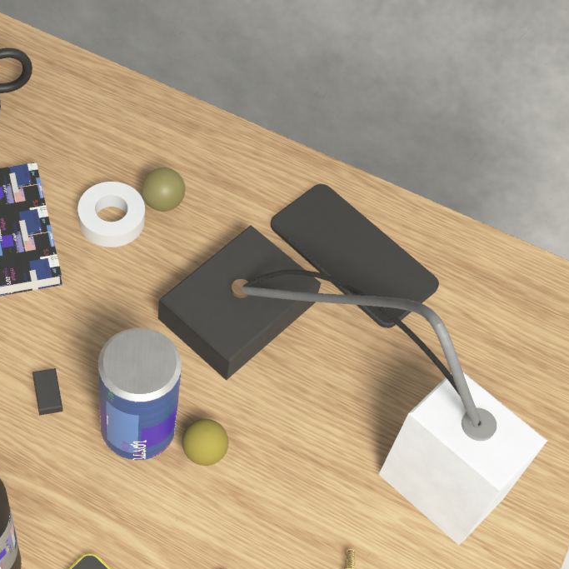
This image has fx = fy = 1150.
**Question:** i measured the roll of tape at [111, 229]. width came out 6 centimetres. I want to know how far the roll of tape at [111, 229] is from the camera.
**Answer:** 104.1 centimetres

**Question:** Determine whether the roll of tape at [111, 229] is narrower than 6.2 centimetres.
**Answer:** yes

